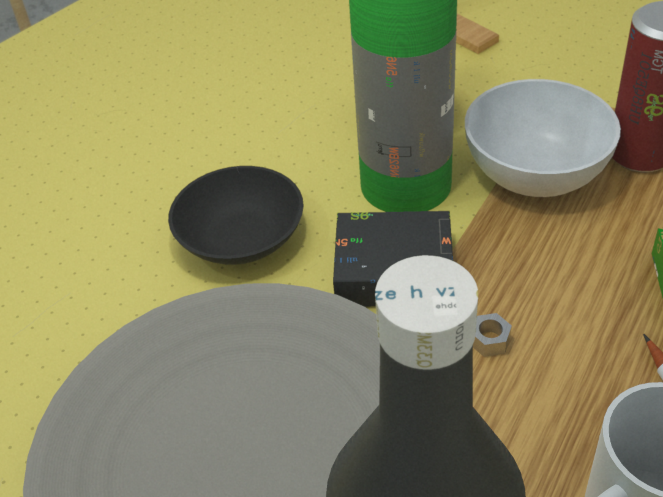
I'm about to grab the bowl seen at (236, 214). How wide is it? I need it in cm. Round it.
10 cm
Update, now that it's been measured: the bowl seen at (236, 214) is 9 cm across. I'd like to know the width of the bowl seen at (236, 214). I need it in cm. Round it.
9 cm
